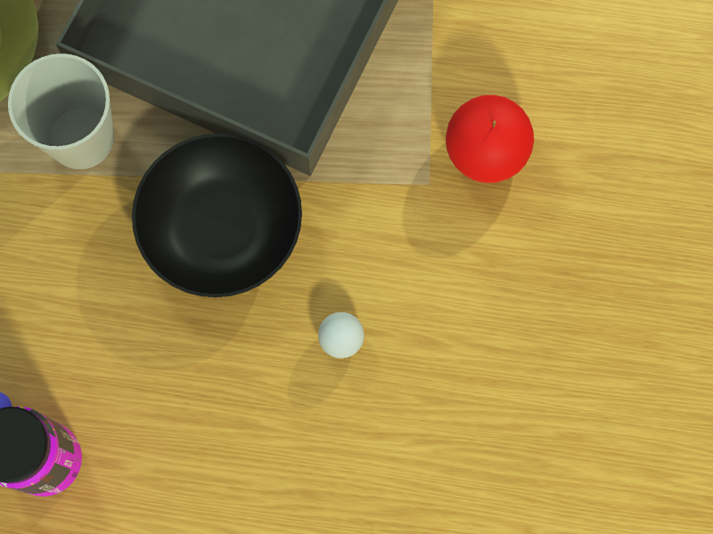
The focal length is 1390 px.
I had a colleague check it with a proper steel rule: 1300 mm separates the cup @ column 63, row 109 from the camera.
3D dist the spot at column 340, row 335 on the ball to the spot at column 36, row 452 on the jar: 281 mm.
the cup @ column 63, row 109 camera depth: 1300 mm.
